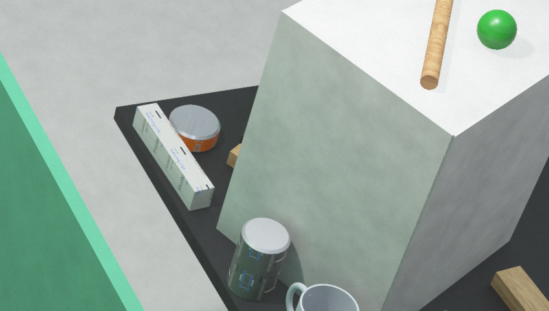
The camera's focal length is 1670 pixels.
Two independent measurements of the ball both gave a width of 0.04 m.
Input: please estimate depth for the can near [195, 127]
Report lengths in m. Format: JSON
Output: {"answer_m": 1.95}
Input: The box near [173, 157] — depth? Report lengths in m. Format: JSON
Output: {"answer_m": 1.89}
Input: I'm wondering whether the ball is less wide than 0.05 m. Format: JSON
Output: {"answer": true}
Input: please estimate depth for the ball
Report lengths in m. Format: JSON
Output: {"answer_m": 1.68}
